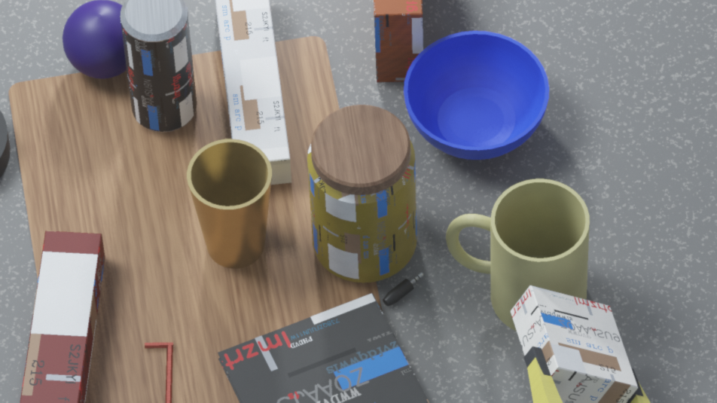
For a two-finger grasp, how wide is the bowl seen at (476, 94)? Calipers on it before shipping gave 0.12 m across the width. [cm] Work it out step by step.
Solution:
Physical size ≈ 12.0 cm (as stated)
No estimate is needed, so the answer is 12.0 cm.
